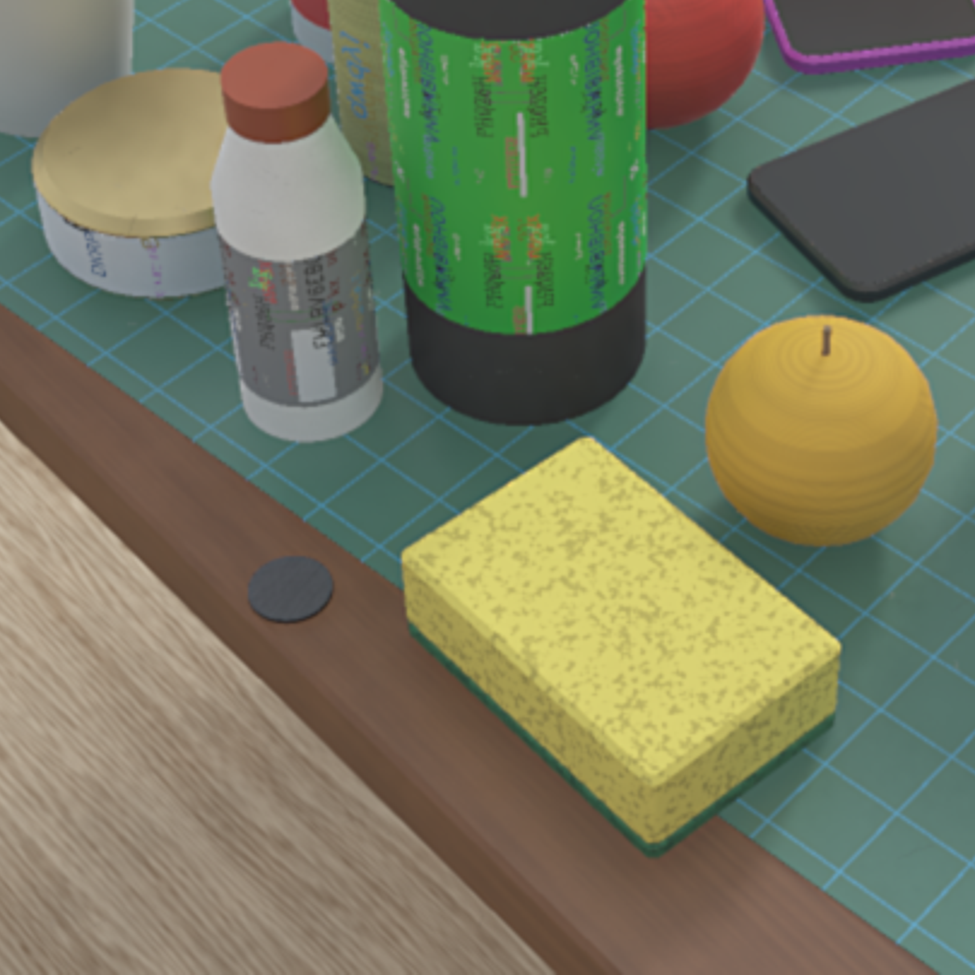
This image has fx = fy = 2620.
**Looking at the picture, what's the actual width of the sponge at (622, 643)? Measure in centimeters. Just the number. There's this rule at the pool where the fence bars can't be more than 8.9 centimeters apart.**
7.5

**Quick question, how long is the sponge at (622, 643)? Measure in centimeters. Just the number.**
11.1

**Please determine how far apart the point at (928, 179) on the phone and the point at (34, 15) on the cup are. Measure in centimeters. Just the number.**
30.3

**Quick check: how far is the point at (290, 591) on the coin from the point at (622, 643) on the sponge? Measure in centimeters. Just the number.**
11.3

